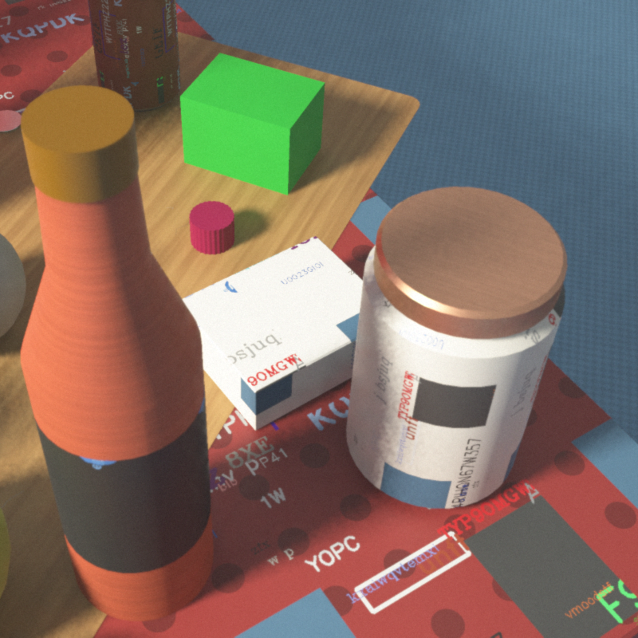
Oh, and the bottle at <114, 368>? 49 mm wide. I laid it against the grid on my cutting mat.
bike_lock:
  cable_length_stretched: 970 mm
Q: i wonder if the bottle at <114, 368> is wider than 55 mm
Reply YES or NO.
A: NO.
